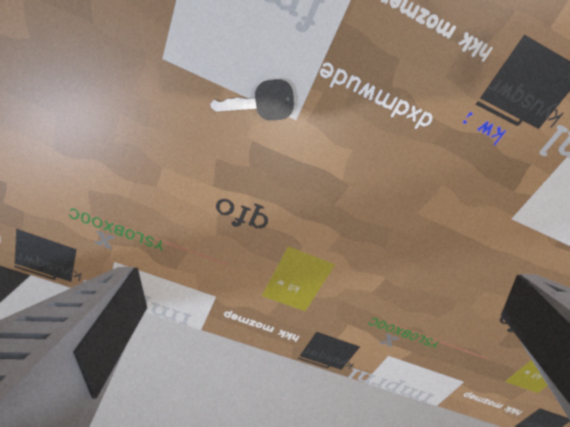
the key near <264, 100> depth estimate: 0.24 m
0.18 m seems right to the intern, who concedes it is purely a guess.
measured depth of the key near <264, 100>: 0.24 m
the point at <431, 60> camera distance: 0.22 m
